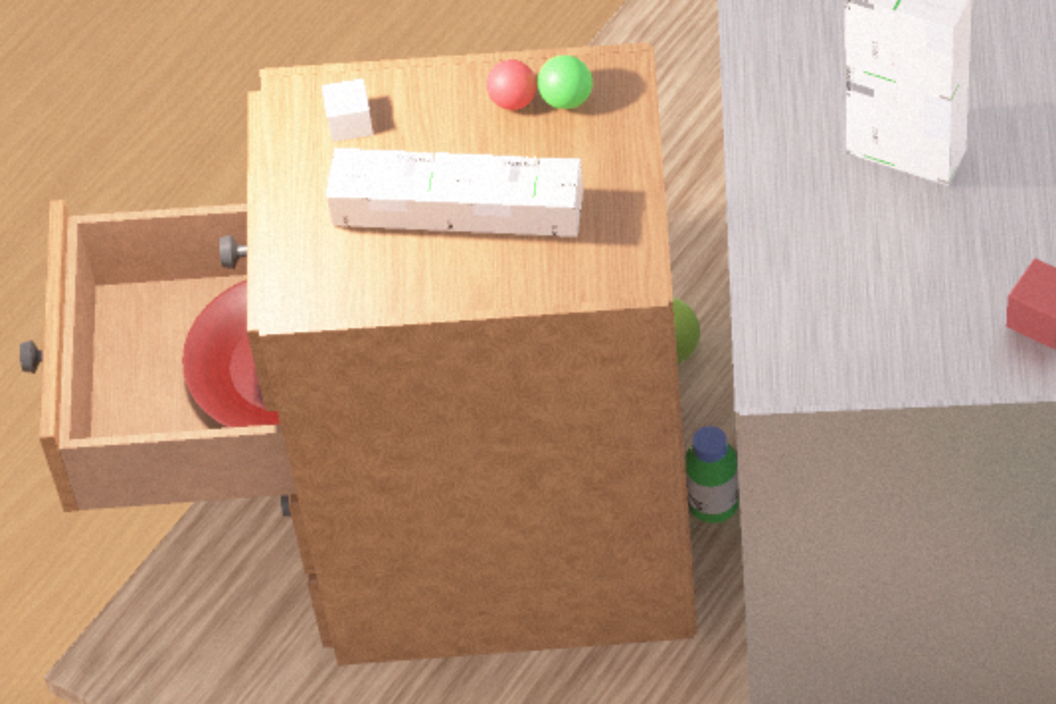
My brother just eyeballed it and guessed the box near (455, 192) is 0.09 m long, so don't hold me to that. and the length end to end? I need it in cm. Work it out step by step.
Distance ≈ 280.7 cm
Opposite edges: (329, 186), (580, 198)
Size in pixels = √((580 − 329)² + (198 − 186)²) = 251 px
Focal length ≈ 3650 px
Real size = distance × size in pixels ÷ focal length = 280.7 × 251 ÷ 3650 = 19.3 cm
